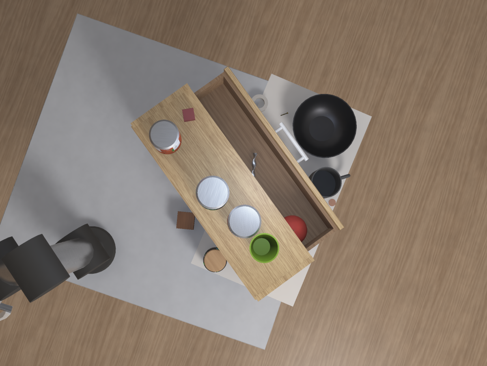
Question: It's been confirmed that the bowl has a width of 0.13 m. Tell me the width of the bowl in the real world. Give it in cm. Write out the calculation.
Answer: Actual size = 13.0 cm (given)
Answer: 13.0 cm
